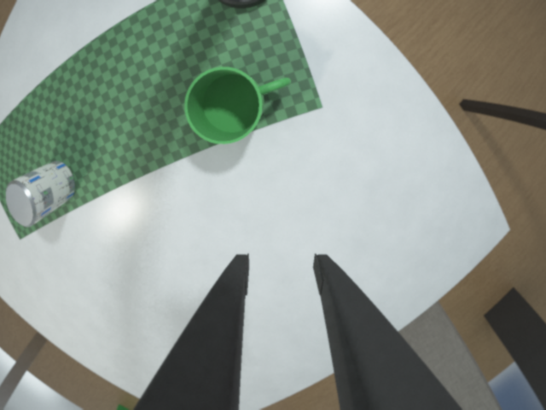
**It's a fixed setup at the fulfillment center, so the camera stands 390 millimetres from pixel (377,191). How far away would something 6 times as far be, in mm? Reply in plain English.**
That would be 2340 millimetres.

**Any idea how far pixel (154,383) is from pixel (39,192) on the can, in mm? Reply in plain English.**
Measured point to point, pixel (39,192) on the can and pixel (154,383) are 383 millimetres apart.

